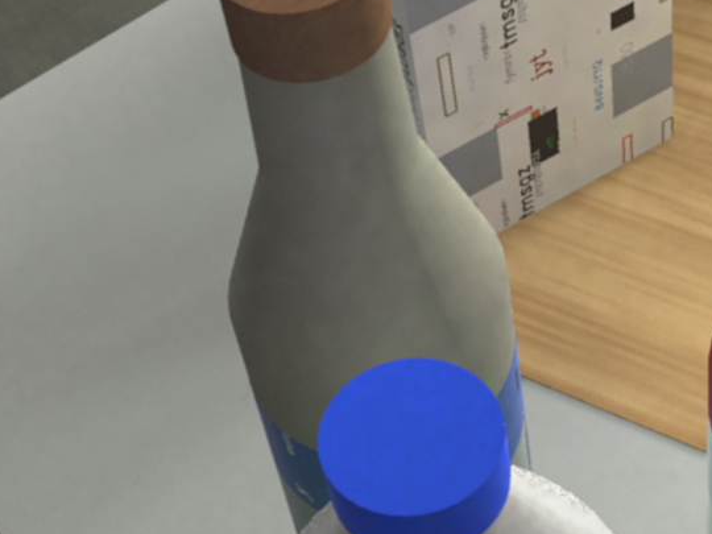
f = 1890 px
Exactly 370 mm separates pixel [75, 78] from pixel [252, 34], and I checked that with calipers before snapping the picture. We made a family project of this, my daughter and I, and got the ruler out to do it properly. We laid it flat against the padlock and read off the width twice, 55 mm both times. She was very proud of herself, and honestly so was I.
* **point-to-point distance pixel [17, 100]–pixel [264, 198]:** 331 mm
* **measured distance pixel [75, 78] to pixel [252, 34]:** 370 mm
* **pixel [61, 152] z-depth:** 697 mm
